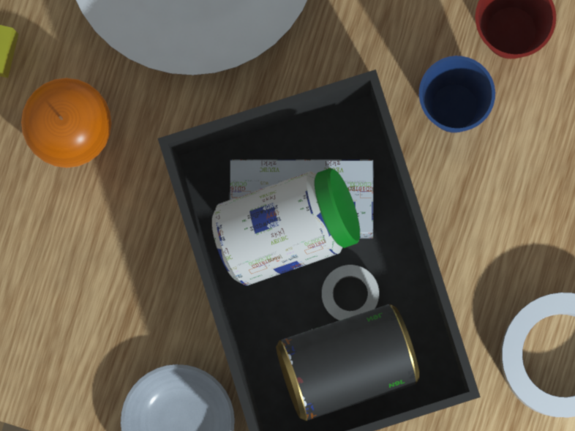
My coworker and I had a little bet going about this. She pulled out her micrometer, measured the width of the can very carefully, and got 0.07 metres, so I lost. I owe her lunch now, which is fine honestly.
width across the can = 0.07 metres
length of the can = 0.11 metres
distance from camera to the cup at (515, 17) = 2.44 metres
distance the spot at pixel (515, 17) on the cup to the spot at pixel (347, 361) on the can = 0.36 metres
